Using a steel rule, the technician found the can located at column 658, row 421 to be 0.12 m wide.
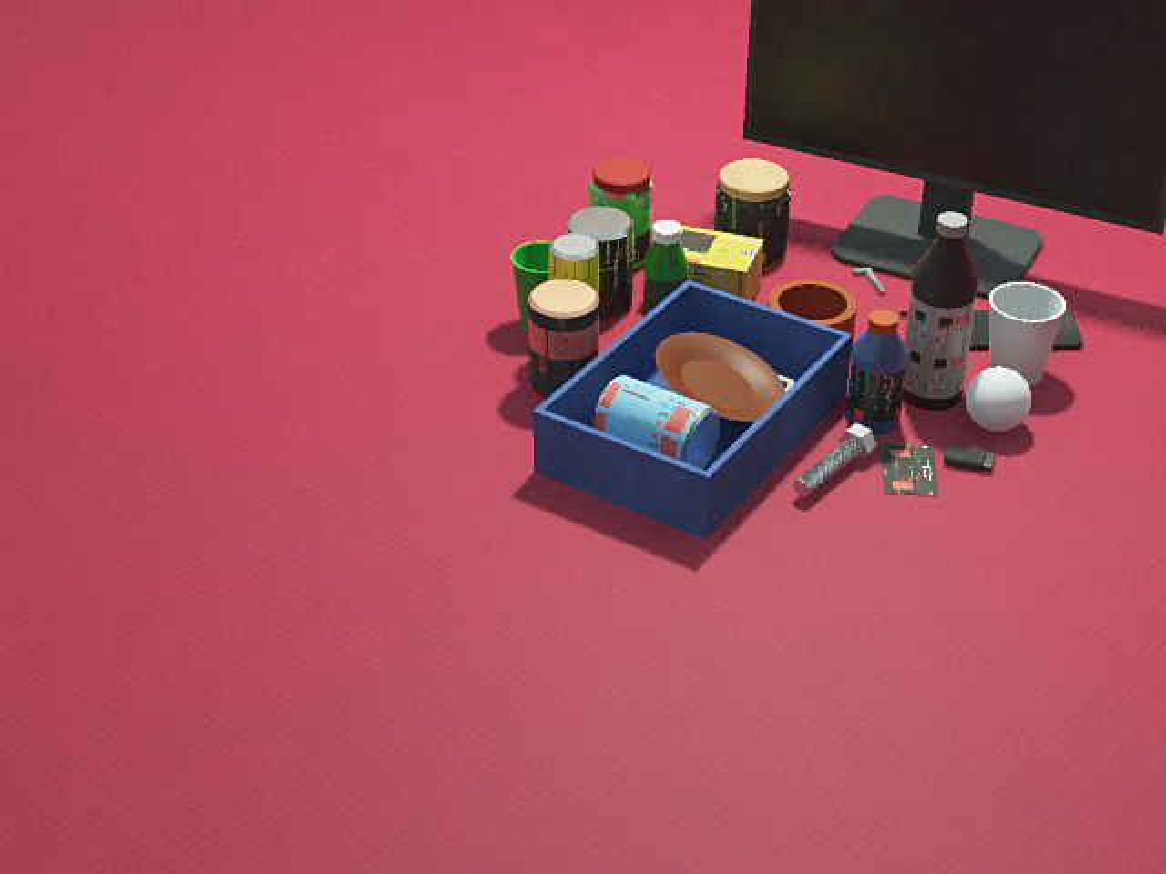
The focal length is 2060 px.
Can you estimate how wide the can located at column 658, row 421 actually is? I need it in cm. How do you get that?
Real span = 12.0 cm (from the question)
There's nothing to calculate: the width is 12.0 cm.
